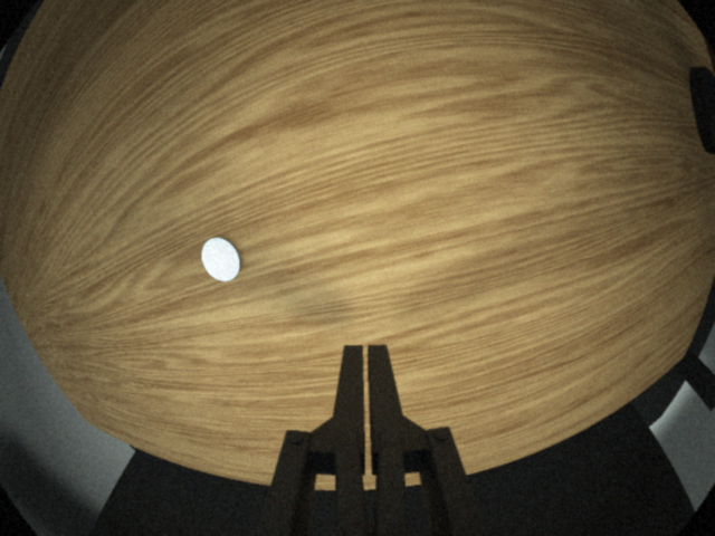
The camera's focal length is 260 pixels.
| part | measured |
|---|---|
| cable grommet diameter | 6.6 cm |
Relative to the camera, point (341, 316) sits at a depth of 13.5 cm.
